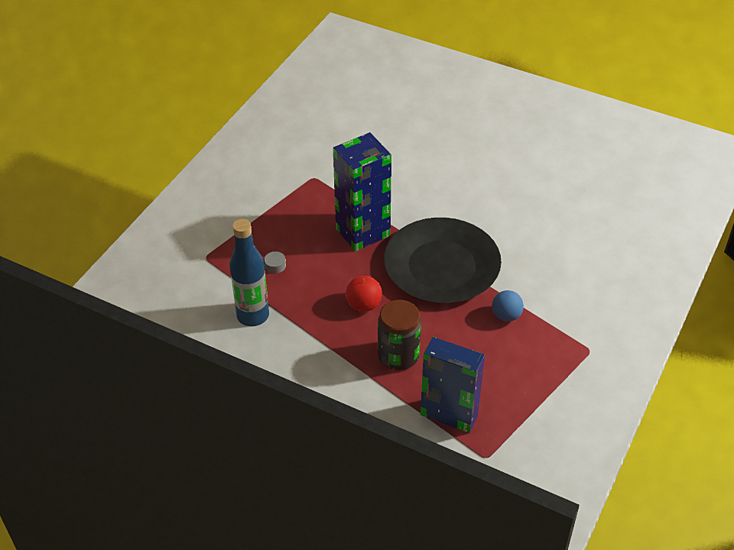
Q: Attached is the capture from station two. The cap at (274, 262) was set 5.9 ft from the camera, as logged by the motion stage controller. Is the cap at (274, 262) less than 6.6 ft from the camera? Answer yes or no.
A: yes
